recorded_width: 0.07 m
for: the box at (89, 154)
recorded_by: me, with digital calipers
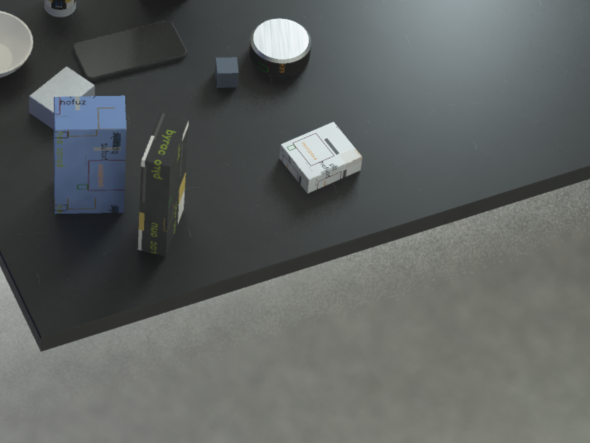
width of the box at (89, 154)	0.07 m.
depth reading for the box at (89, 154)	2.66 m.
